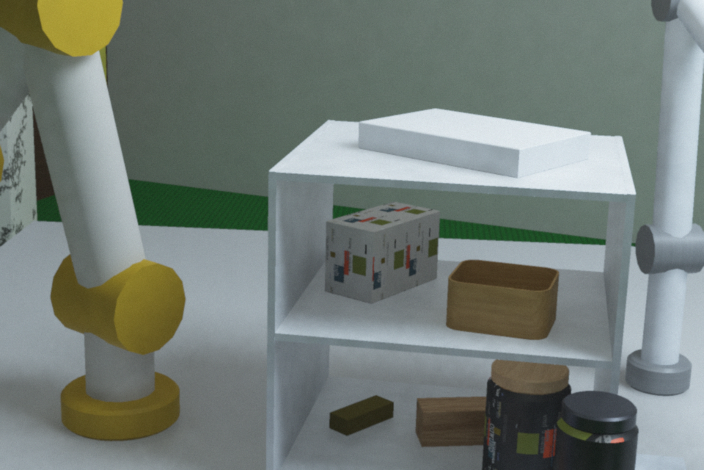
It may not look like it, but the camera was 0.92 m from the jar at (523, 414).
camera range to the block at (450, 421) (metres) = 1.02
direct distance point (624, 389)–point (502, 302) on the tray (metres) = 0.315
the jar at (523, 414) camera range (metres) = 0.92
